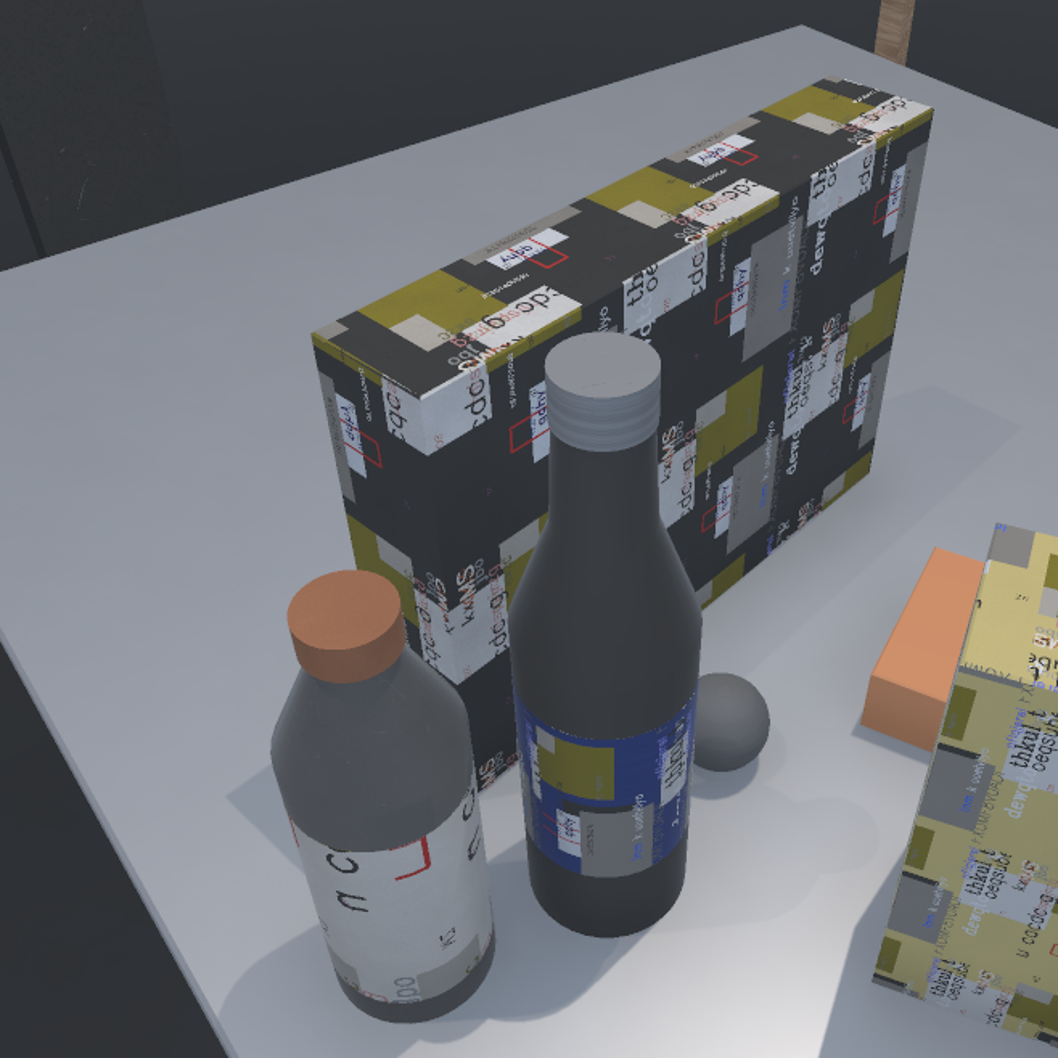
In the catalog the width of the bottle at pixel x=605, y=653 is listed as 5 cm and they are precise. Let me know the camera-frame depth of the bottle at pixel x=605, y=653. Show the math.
True size ≈ 5.0 cm (from the question)
Edge pixels: (508, 634), (700, 634)
Size in the image = 700 - 508 = 192 px
Focal length ≈ 1230 px
Distance from the camera = focal length * true size / size in the image = 1230 * 5.0 / 192 = 32.0 cm
